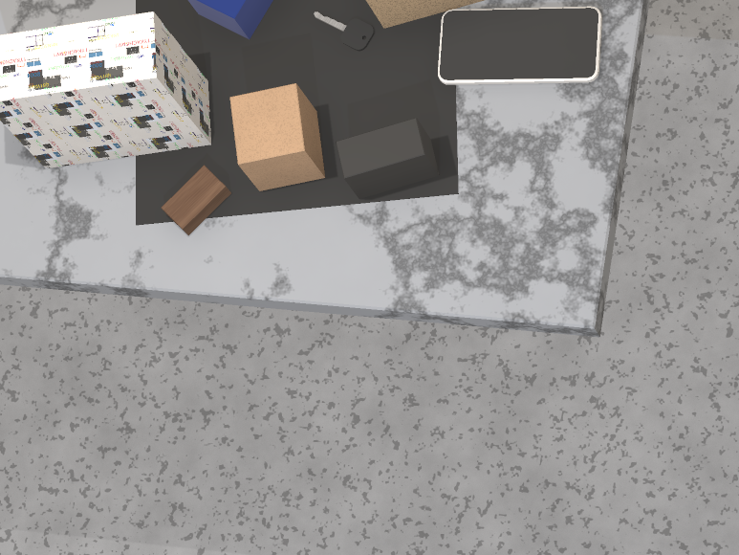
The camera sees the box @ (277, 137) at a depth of 3.44 metres.
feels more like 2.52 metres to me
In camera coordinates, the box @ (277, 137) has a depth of 3.44 metres.
